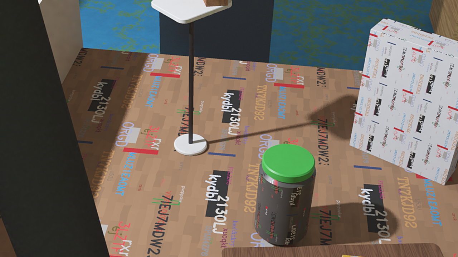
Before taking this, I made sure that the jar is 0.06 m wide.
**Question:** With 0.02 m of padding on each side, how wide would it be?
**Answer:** It works out to 0.1 m.

